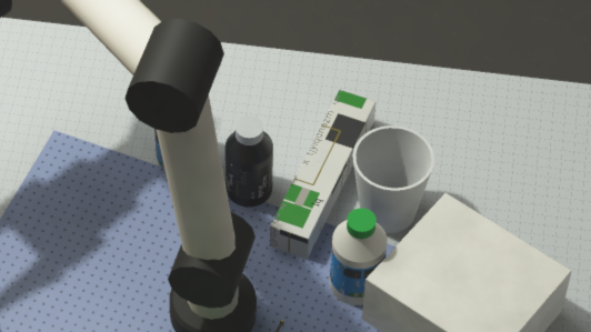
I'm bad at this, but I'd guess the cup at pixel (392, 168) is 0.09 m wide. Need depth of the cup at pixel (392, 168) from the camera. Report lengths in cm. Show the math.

Actual size ≈ 8.0 cm
Edges: (353, 164), (424, 190)
Apparent size = √((424 − 353)² + (190 − 164)²) = 76 px
Focal length ≈ 1950 px
Distance = focal length × actual size ÷ apparent size = 1950 × 8.0 ÷ 76 = 205.3 cm
